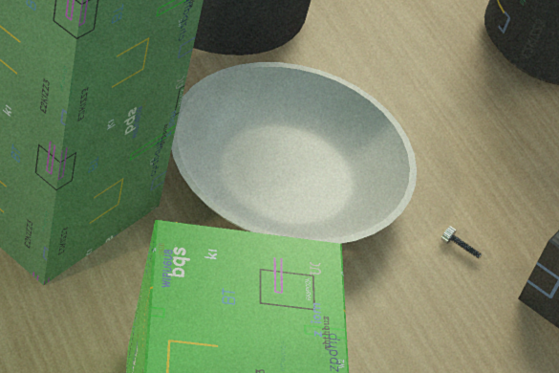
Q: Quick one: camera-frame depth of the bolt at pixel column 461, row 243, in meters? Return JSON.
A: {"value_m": 0.572}
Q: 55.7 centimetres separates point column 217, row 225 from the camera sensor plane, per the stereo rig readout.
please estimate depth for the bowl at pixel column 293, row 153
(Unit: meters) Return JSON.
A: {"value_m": 0.589}
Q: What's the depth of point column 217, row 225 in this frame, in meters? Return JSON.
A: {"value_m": 0.557}
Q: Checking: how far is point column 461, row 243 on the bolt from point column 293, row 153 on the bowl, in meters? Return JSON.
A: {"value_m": 0.082}
